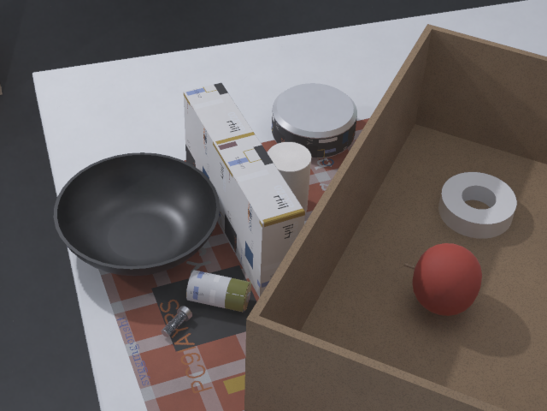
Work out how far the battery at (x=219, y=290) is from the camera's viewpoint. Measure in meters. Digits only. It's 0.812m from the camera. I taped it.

0.812

